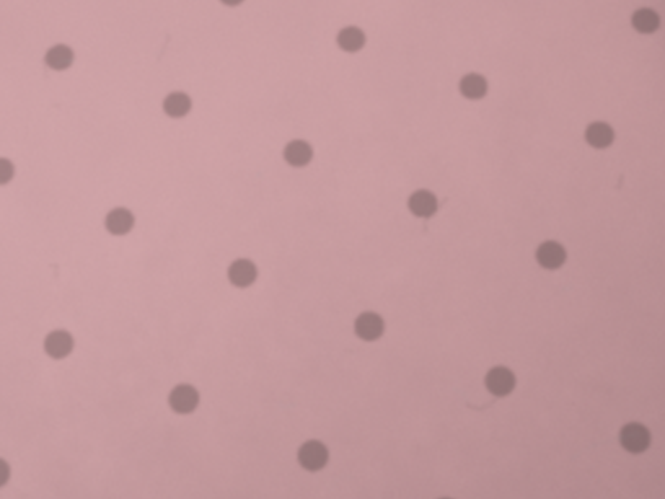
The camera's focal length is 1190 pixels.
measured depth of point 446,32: 13.9 in
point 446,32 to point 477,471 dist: 5 in
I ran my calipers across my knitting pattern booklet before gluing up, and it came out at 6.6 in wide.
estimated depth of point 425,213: 13.3 in
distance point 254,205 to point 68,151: 2.2 in
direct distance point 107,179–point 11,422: 2.9 in
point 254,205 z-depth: 13.4 in
